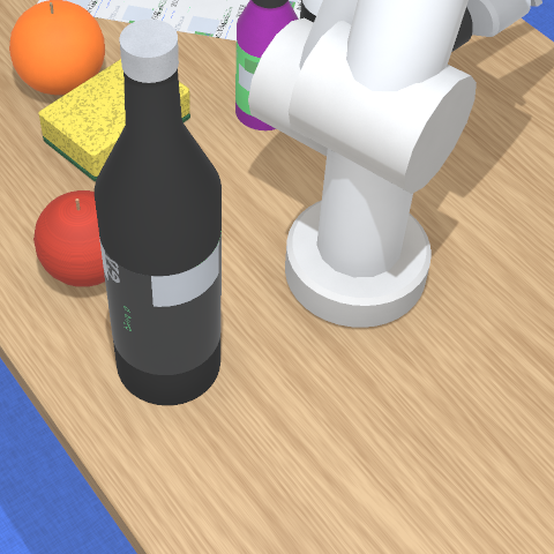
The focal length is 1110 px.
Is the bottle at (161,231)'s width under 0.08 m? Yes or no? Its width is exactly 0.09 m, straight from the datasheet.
No
